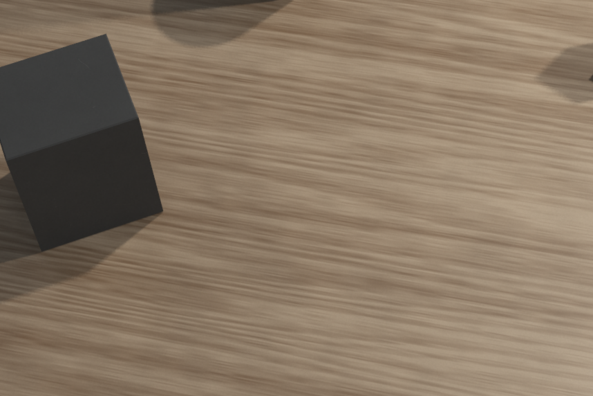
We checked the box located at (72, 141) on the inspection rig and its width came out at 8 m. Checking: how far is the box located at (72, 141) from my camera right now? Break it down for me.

8 m can't be right, so I'll go by the picture.
Physical span ~ 8.0 cm
Opposite edges: (7, 163), (138, 119)
Apparent span = sqrt((138 - 7)**2 + (163 - 119)**2) = 138 px
Focal length ~ 1540 px
Depth = focal length * physical span / apparent span = 1540 * 8.0 / 138 = 89.3 cm
